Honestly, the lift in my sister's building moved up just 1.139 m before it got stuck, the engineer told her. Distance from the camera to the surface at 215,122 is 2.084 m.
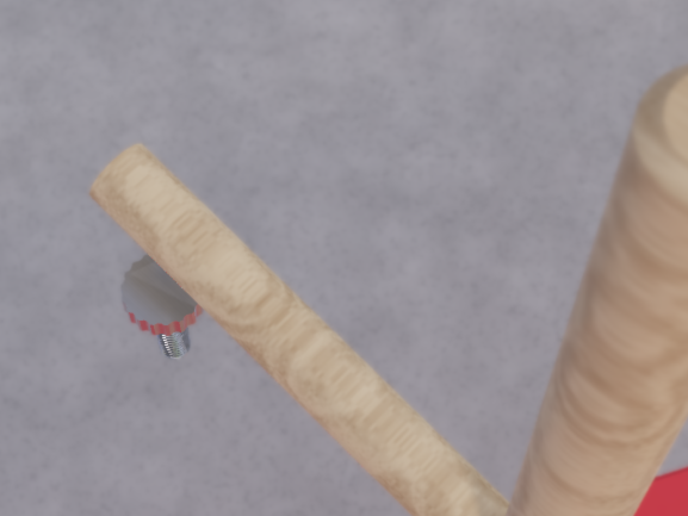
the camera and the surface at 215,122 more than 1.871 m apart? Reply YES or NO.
YES
